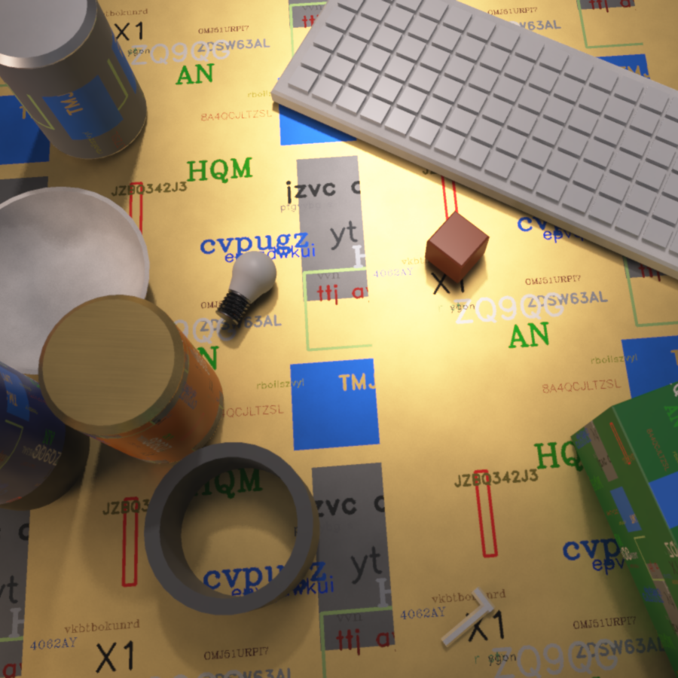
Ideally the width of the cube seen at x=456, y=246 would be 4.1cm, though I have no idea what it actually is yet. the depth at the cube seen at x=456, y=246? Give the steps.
True size ≈ 3.2 cm
Edges: (436, 231), (476, 262)
Size in the image = √((476 − 436)² + (262 − 231)²) = 51 px
Focal length ≈ 780 px
Depth = focal length × true size ÷ size in the image = 780 × 3.2 ÷ 51 = 48.9 cm
